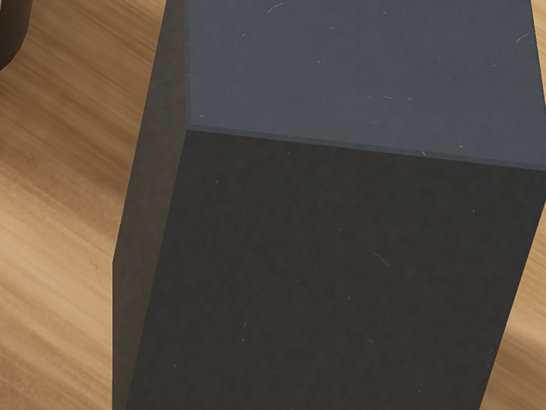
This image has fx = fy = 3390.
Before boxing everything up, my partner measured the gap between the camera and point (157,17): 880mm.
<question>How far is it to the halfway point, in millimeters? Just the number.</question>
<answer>440</answer>
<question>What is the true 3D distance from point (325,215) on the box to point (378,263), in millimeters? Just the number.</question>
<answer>18</answer>
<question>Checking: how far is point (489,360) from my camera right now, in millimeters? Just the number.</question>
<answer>739</answer>
